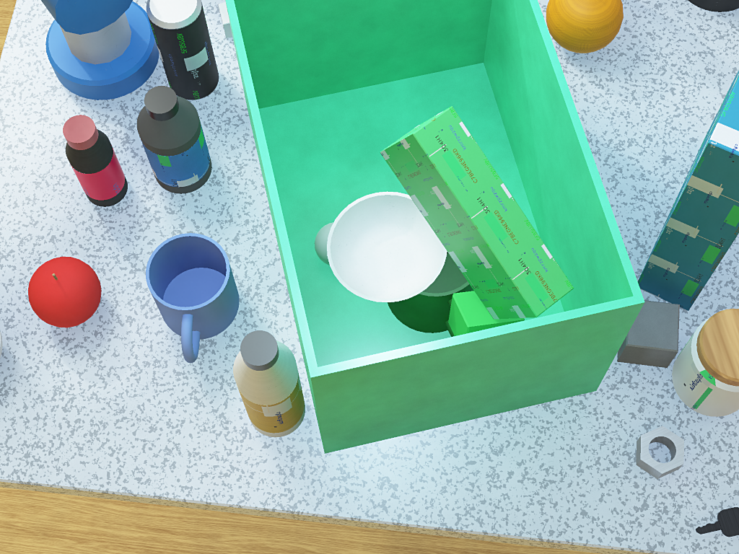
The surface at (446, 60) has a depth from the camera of 121 cm.
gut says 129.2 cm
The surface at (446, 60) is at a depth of 121 cm.
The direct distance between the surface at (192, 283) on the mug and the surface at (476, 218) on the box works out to 35.6 cm.
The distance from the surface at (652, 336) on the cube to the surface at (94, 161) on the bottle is 54.2 cm.
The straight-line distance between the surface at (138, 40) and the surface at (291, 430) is 44.4 cm.
